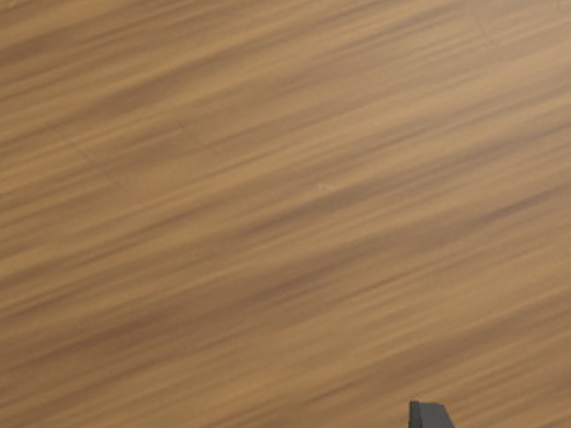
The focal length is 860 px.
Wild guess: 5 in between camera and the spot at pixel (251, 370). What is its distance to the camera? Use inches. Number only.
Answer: 6.9
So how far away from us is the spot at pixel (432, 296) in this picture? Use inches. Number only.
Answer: 7
